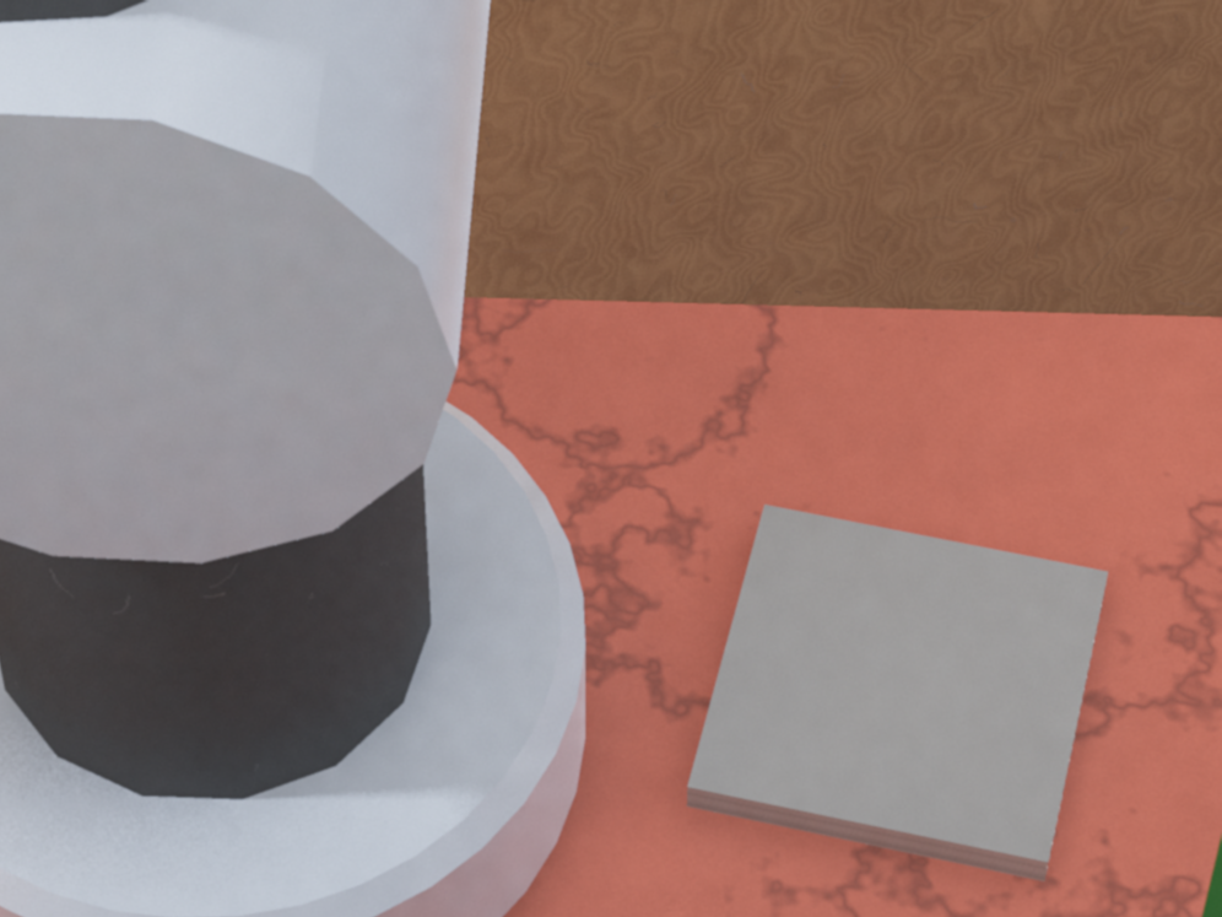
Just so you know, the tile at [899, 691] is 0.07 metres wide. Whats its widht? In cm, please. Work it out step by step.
Physical size ≈ 7.0 cm (your figure)
Answer: 7.0 cm
